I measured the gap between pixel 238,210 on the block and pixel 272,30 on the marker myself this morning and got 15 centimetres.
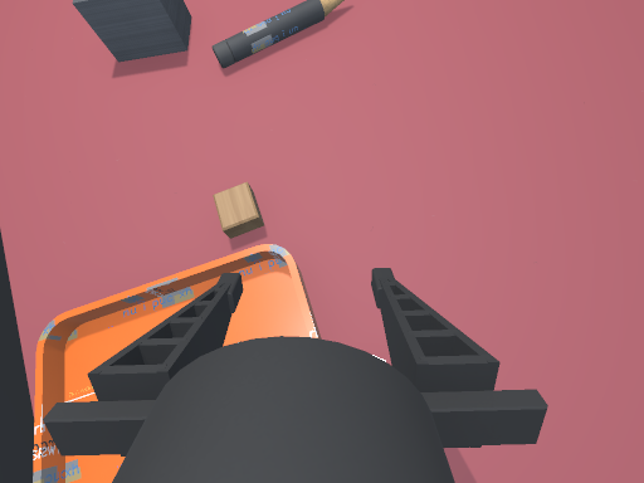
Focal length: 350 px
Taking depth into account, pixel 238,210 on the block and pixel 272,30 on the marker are 15 centimetres apart.
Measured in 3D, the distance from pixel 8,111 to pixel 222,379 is 35.4 centimetres.
